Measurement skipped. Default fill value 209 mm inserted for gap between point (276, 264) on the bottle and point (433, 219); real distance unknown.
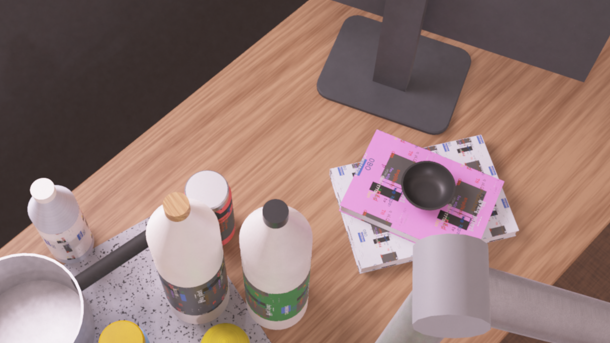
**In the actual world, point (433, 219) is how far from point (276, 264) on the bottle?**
336 mm

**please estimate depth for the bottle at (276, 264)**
1072 mm

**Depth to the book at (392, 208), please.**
1330 mm

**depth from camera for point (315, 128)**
1434 mm

